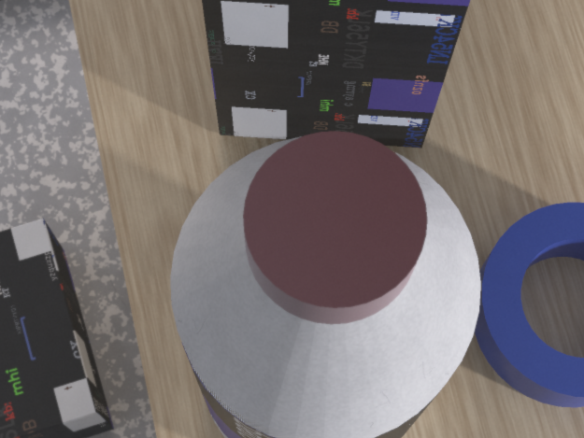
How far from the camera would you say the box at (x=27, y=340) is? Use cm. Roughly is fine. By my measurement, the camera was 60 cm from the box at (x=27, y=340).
60 cm.

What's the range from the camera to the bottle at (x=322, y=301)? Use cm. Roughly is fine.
17 cm.

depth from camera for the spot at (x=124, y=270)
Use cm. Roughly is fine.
30 cm.

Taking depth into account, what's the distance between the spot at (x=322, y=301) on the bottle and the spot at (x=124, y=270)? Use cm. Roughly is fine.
14 cm.

